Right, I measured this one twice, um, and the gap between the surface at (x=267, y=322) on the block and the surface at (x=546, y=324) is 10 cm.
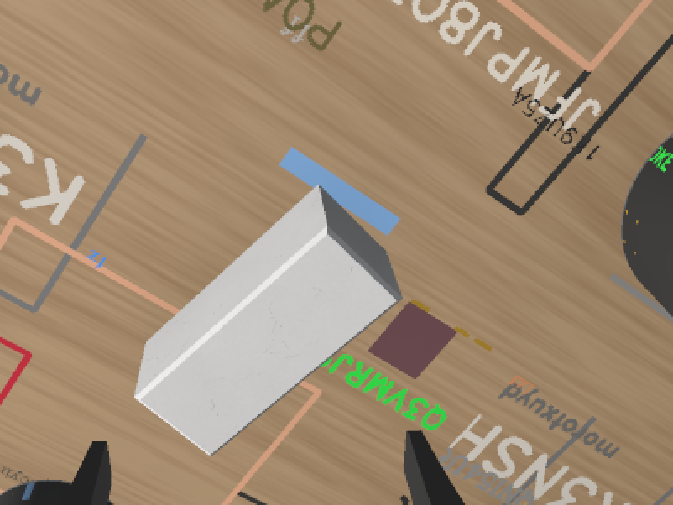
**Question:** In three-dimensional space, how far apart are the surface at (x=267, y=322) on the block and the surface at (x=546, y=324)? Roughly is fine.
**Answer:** 10 cm

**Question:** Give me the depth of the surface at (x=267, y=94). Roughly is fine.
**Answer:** Depth: 24 cm.

